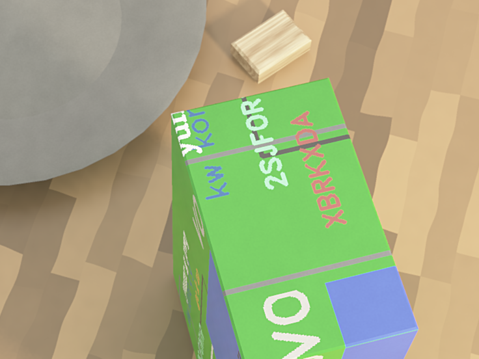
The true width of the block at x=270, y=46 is 1 in.
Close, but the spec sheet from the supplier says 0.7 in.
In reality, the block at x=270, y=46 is 0.7 in wide.
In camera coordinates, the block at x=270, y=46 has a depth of 19.1 in.
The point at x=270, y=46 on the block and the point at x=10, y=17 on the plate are 3.9 in apart.
